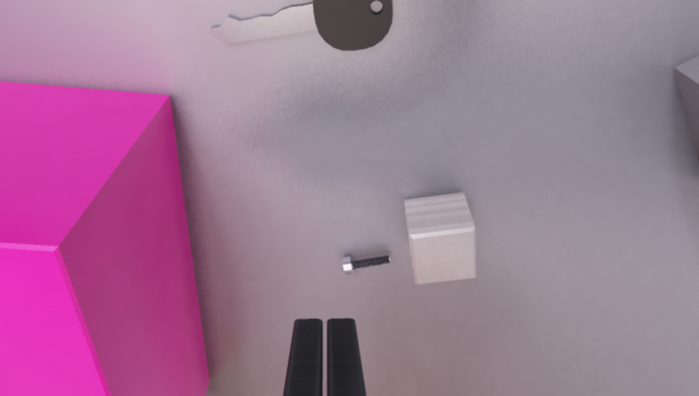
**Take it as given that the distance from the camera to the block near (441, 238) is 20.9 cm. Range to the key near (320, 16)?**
That's 17.9 cm.

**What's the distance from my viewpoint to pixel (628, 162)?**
Depth: 22 cm.

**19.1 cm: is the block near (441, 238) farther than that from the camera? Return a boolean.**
true

